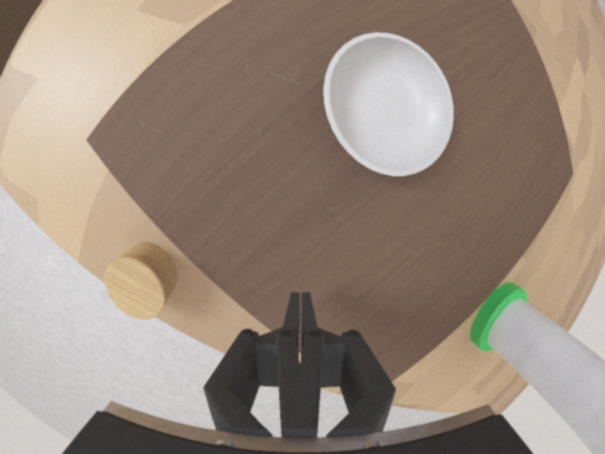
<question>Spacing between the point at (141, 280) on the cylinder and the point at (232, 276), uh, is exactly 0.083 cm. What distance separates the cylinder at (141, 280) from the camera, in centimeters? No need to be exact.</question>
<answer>Roughly 13 cm.</answer>
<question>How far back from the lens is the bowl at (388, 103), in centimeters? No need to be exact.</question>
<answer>Approximately 14 cm.</answer>
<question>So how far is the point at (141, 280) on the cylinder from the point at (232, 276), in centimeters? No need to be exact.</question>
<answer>It looks closer to 6 cm, so I'd double-check that 0.083 cm.</answer>
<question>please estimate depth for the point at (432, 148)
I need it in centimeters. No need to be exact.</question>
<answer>Depth: 14 cm.</answer>
